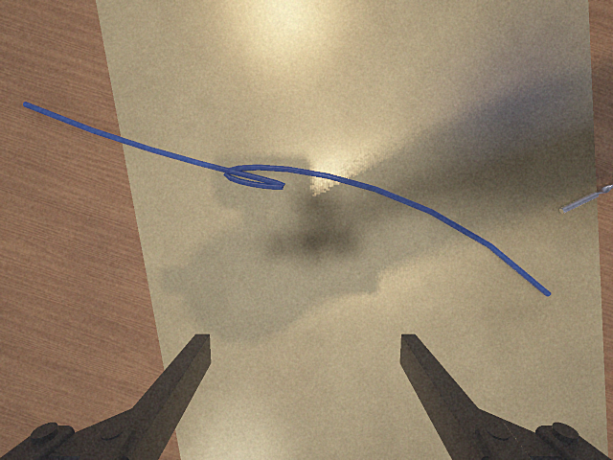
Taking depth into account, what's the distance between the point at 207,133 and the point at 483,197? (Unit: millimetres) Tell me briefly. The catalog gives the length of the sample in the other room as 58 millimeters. About 208 millimeters, straight-line.
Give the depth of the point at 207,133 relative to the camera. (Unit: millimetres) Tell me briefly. 219 millimeters.
